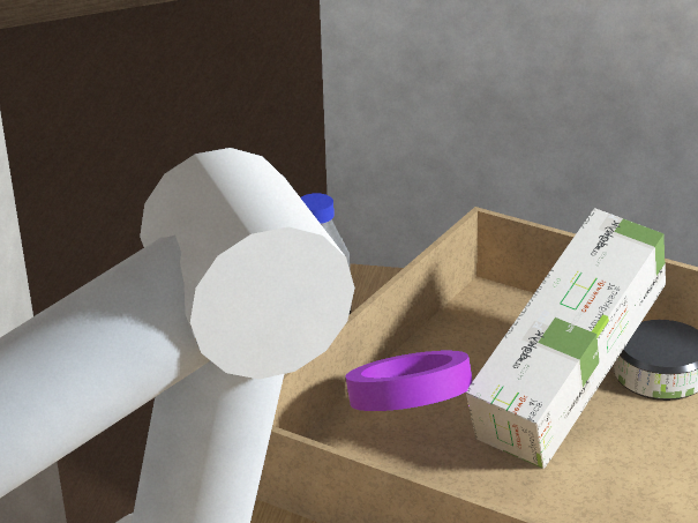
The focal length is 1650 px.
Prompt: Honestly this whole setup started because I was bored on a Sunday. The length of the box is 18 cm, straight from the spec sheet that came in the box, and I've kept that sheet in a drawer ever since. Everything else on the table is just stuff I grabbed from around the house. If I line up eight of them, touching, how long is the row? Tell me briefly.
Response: Going by the figure you gave, it's 144 cm.

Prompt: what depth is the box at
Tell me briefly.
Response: That's 107 cm.

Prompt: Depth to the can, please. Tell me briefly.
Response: 114 cm.

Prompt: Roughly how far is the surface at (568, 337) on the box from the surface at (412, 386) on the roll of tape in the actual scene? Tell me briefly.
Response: I get 11 cm.

